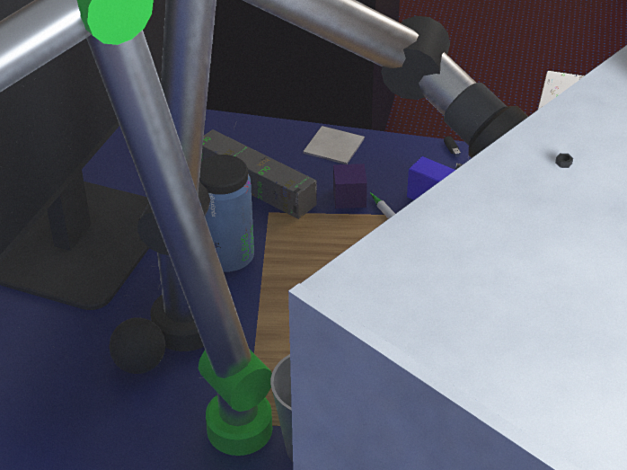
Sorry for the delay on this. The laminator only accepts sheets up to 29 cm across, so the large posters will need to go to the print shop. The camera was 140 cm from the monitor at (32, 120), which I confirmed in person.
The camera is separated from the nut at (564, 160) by 80 cm.
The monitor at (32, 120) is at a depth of 140 cm.
